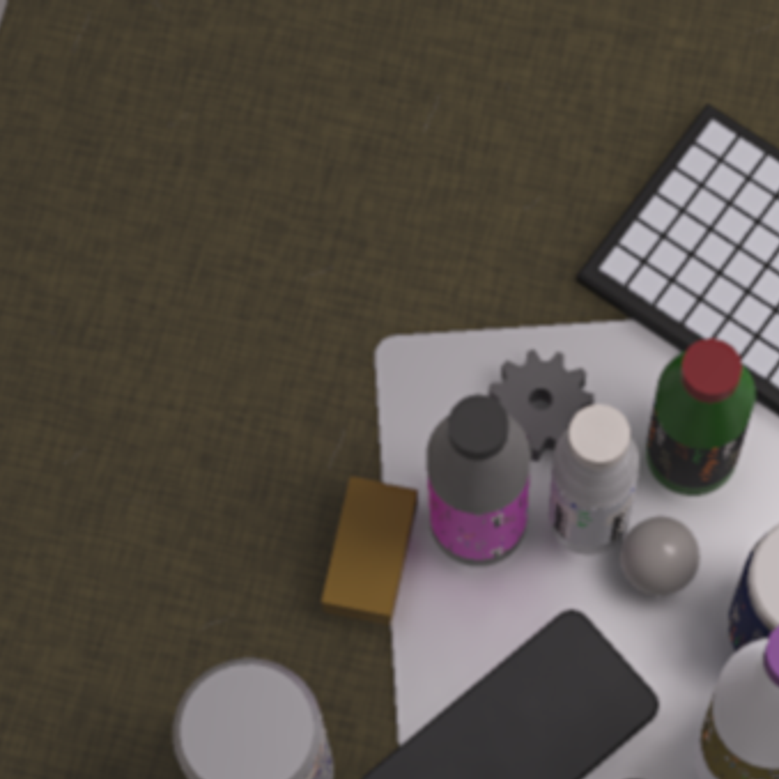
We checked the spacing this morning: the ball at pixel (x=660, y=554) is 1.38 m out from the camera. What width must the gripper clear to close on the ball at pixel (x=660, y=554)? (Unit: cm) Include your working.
Distance from the camera ~ 138.0 cm, as given
Endpoints: (621, 556), (699, 556)
Apparent size = 699 - 621 = 78 px
Focal length ~ 2680 px
True size = distance from the camera * apparent size / focal length = 138.0 * 78 / 2680 = 4.0 cm
